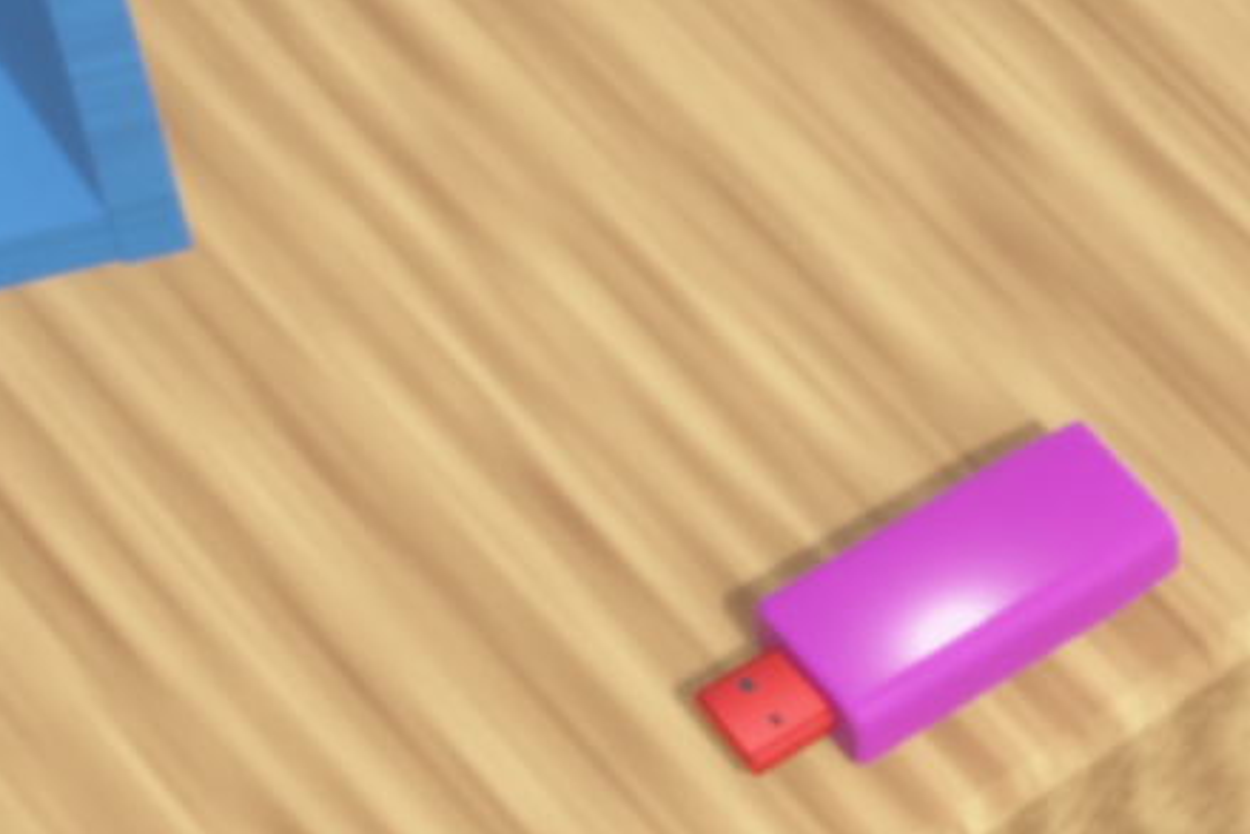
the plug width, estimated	0.014 m
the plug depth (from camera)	0.339 m
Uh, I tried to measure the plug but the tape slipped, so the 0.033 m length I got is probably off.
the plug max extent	0.036 m
